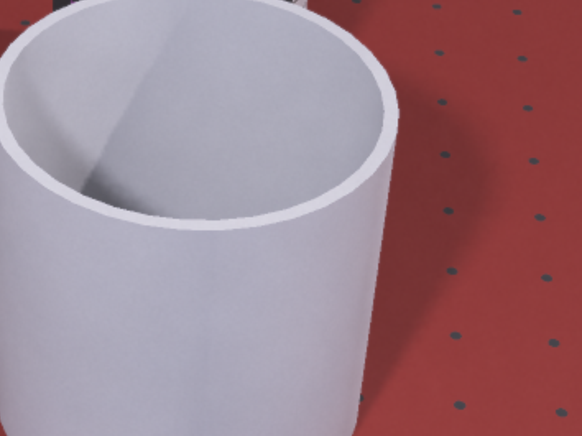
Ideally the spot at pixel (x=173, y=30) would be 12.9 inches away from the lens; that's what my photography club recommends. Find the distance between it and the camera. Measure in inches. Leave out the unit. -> 17.8
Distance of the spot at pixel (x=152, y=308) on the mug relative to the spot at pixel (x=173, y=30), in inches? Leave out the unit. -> 3.2
